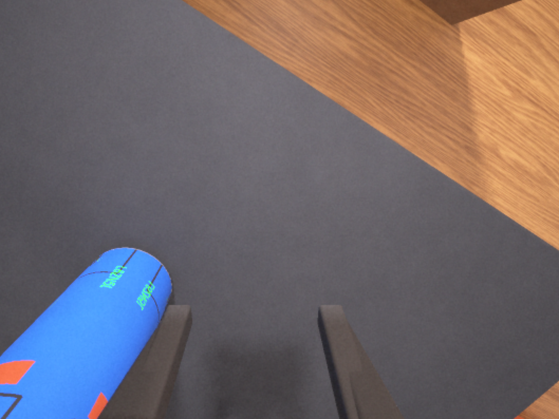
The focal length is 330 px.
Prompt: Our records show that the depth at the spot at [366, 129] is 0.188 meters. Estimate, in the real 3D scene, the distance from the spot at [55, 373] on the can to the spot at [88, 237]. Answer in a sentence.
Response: Measured in 3D, the distance from the spot at [55, 373] on the can to the spot at [88, 237] is 0.106 meters.

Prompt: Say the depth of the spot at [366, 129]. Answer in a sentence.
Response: The camera is separated from the spot at [366, 129] by 0.188 meters.

